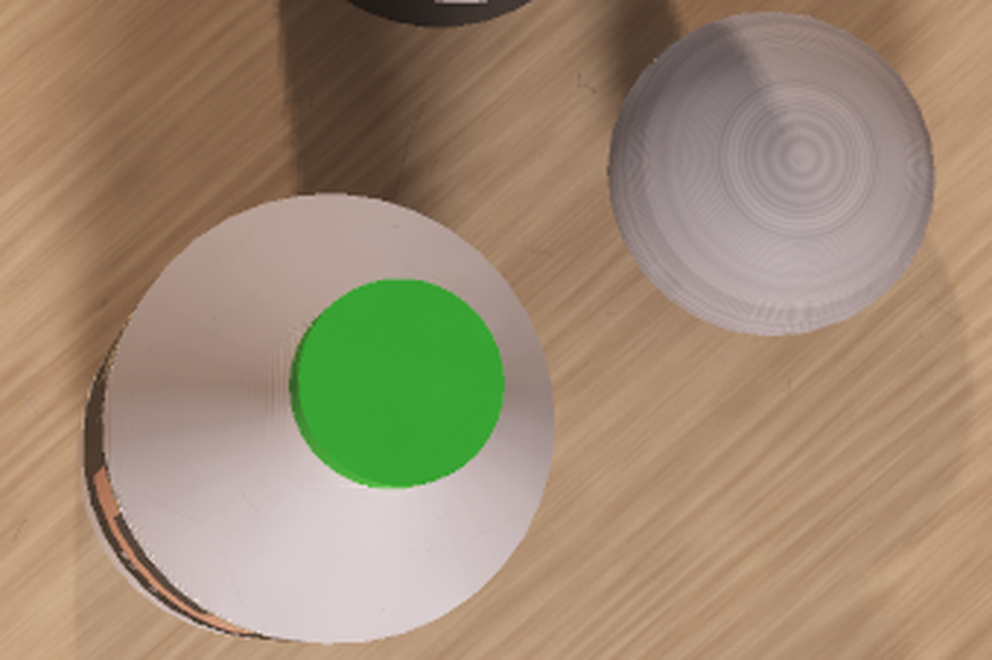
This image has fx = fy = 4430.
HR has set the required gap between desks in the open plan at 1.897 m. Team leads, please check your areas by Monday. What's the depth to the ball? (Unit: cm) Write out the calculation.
Actual size ~ 6.5 cm
Edge pixels: (655, 59), (886, 290)
Size in pixels = sqrt((886 - 655)**2 + (290 - 59)**2) = 327 px
Distance = focal length * actual size / size in pixels = 4430 * 6.5 / 327 = 88.1 cm
